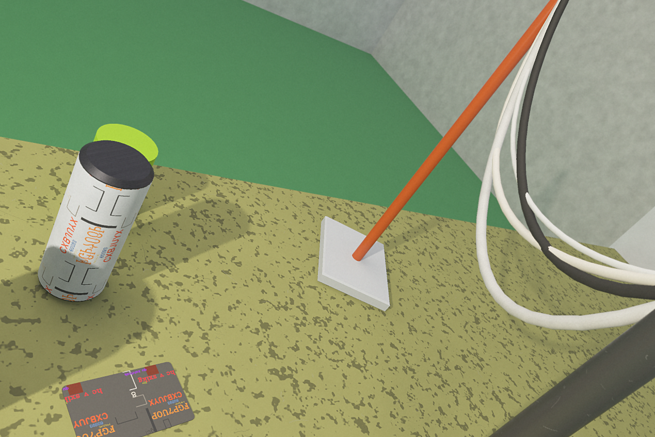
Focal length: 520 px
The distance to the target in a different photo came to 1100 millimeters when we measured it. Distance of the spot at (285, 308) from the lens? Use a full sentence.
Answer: The camera is separated from the spot at (285, 308) by 560 millimeters.
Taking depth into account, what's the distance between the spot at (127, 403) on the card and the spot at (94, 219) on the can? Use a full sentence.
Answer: The distance from the spot at (127, 403) on the card to the spot at (94, 219) on the can is 140 millimeters.
